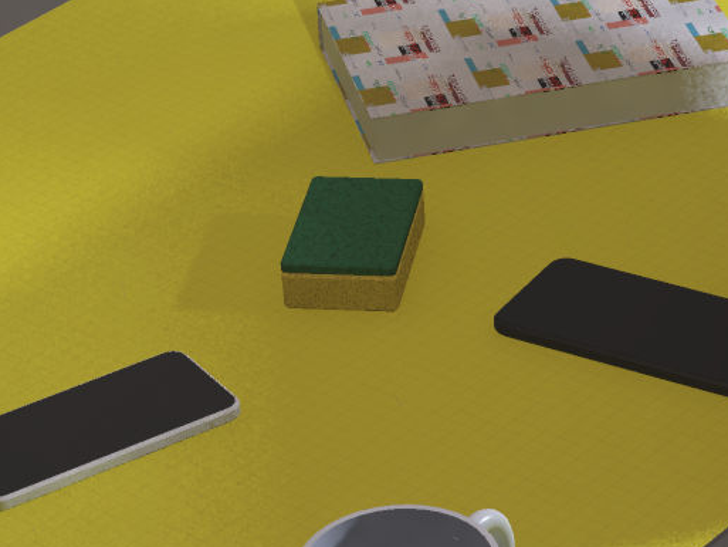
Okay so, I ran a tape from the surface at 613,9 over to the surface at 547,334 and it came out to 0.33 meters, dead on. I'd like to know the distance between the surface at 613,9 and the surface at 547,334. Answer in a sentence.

The answer is 0.33 meters.

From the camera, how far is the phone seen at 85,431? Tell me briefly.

1.72 meters from the camera.

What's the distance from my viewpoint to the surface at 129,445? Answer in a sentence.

The depth is 1.7 meters.

